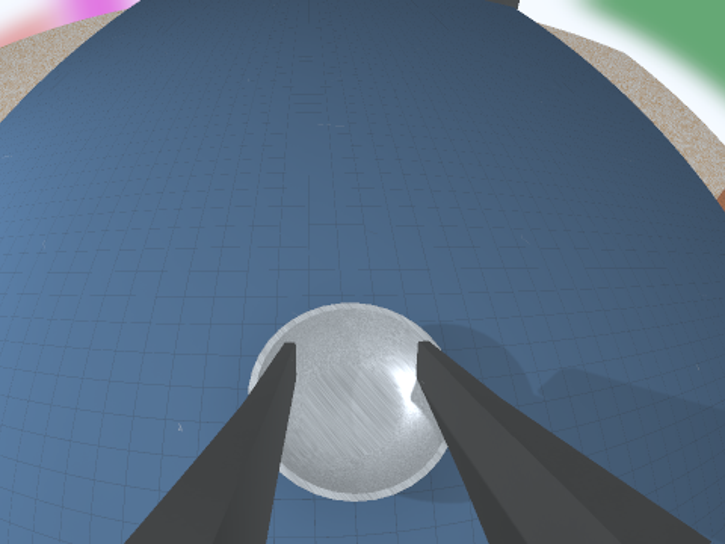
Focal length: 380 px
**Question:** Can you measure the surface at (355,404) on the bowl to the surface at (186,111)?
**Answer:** around 30.6 cm

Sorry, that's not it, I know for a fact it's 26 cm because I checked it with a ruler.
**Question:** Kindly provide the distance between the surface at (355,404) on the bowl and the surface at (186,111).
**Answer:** 26 cm

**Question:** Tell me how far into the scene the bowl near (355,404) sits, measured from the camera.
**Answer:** around 14.6 cm

